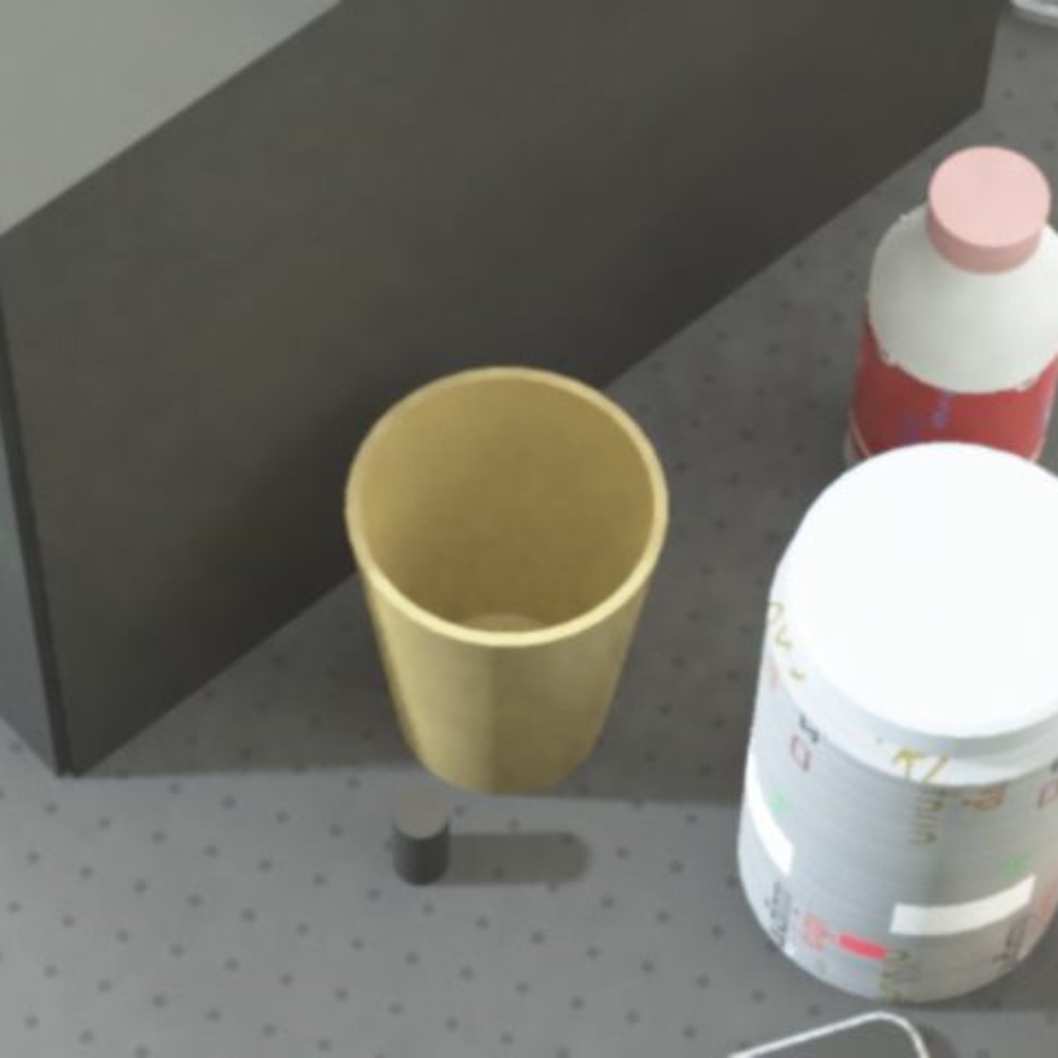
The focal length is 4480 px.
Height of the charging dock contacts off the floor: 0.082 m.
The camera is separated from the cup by 1.18 m.
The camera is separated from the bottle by 1.14 m.
